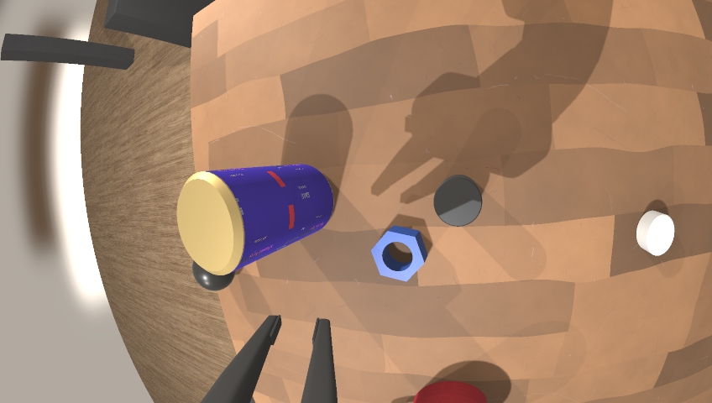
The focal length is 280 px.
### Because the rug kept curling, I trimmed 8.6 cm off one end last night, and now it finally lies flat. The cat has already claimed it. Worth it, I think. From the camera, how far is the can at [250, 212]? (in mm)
About 154 mm

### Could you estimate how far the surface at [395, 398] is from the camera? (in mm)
About 266 mm

